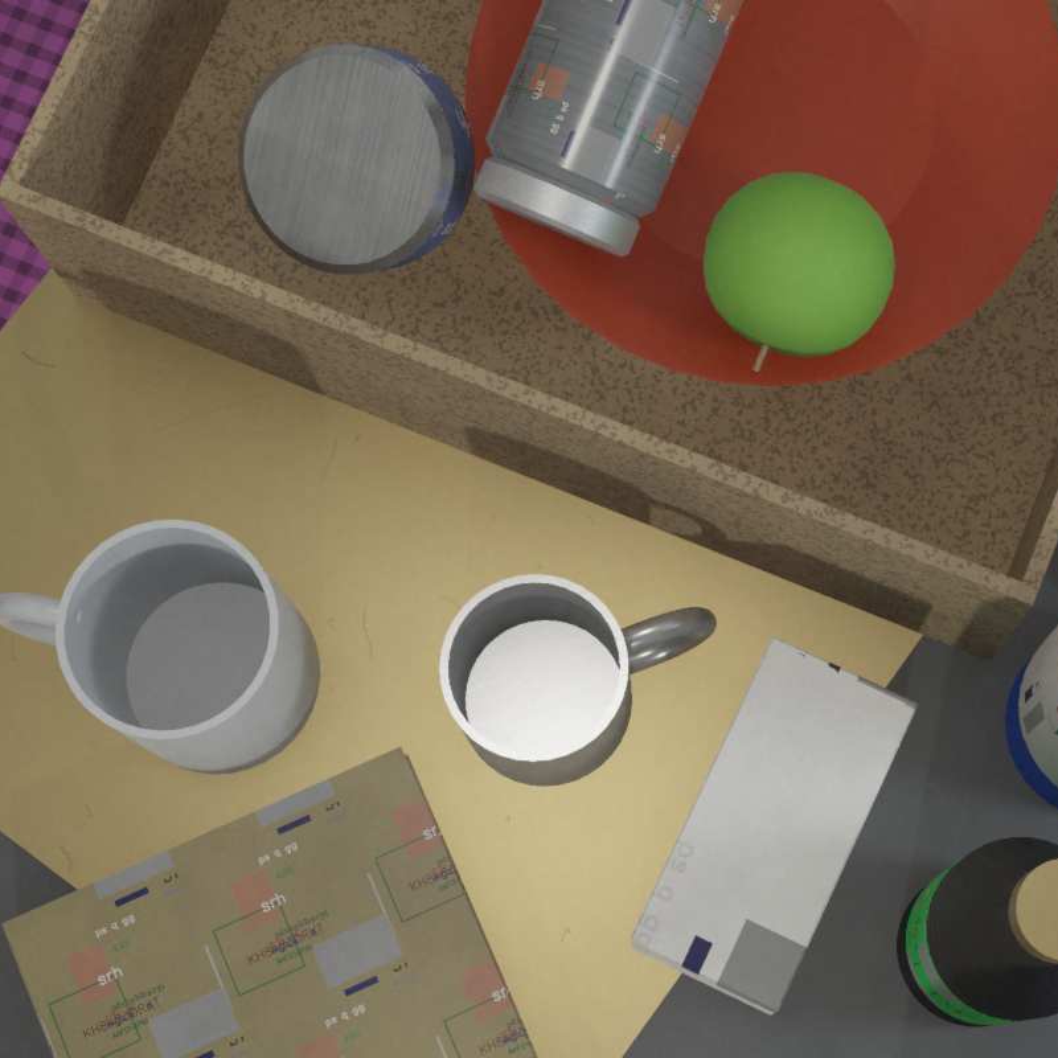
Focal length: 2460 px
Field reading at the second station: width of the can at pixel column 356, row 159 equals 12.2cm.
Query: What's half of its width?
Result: 6.1cm
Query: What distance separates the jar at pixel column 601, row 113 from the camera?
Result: 120.2cm
